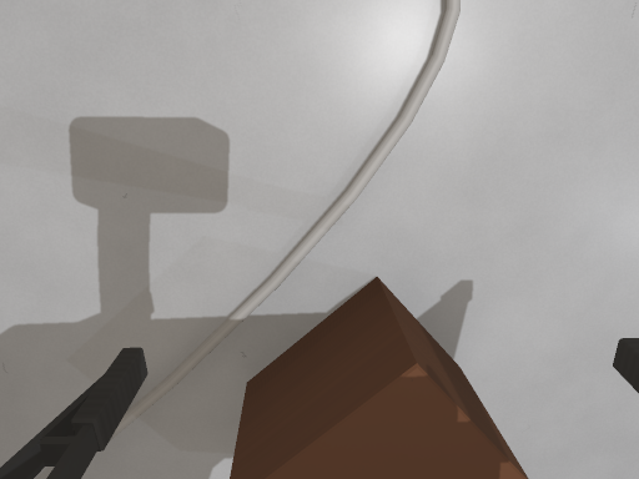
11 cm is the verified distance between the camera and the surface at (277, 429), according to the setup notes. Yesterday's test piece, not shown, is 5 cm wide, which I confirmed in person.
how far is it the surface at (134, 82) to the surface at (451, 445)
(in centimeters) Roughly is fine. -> 12
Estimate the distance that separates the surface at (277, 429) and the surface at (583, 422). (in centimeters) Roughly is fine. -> 12
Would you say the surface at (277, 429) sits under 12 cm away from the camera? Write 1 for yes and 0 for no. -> 1
